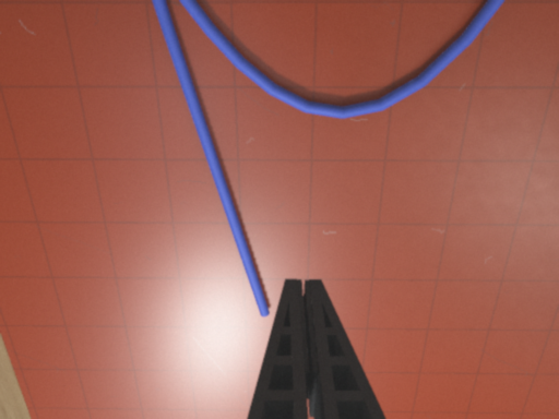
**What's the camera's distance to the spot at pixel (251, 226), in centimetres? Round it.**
27

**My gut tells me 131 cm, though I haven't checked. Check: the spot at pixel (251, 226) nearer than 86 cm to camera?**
yes

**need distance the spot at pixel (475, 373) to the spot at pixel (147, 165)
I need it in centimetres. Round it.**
24

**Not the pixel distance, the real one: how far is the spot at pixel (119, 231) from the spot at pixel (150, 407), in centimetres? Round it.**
14

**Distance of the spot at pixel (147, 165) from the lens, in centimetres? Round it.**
25

